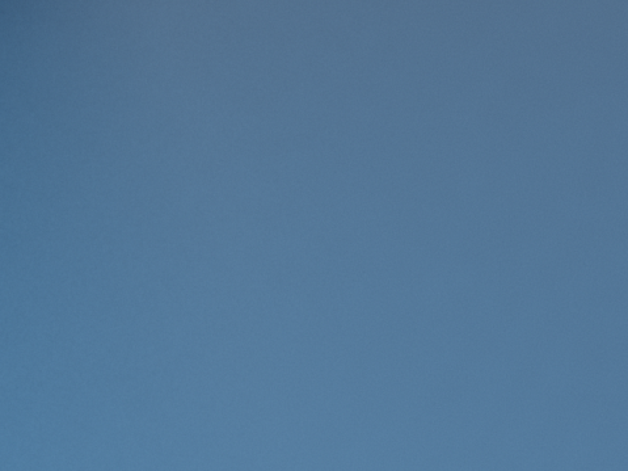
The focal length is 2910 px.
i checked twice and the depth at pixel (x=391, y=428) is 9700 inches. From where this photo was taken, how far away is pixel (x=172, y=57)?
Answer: About 45 inches from the camera.
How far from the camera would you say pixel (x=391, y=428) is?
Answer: I think there's been a mix-up: it looks like 34 inches, not 9700 inches.
